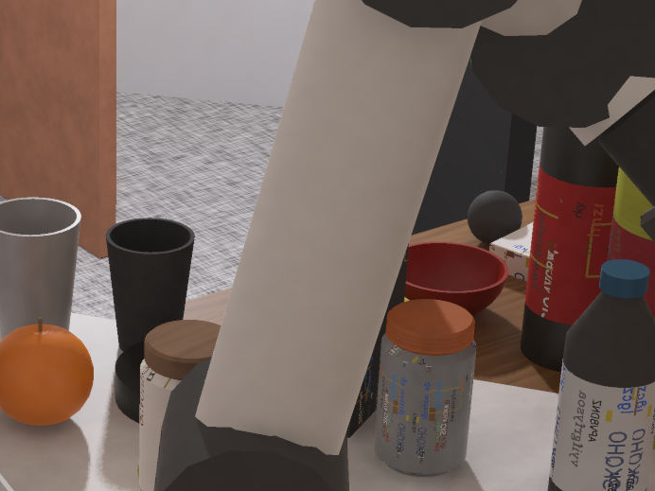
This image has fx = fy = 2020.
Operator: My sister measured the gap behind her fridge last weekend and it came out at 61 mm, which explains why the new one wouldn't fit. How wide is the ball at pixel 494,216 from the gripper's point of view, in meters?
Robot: That'd be about 0.04 m.
